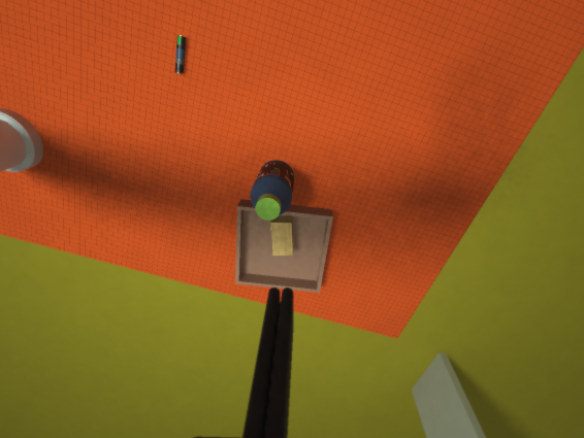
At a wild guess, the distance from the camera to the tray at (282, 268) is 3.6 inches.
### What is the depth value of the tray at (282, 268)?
Approx. 22 inches

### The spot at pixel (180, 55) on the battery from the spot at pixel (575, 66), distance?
Approx. 54.7 inches

